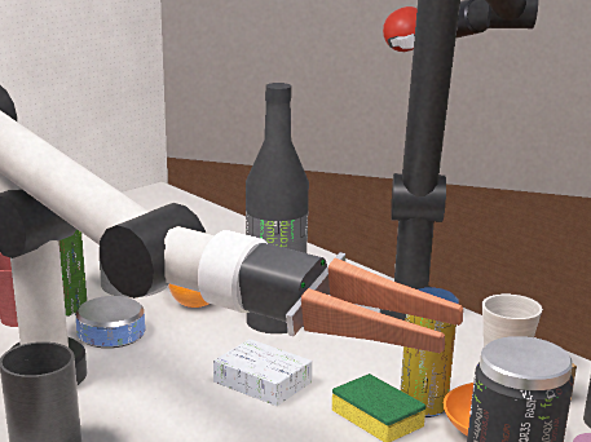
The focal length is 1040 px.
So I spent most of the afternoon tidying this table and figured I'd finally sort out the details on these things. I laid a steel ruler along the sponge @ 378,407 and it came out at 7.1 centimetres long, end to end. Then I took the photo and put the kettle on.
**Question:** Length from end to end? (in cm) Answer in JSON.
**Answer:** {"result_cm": 7.1}

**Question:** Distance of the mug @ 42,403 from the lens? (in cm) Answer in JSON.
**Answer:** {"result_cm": 75}

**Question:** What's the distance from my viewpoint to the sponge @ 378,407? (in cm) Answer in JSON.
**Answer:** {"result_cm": 81.1}

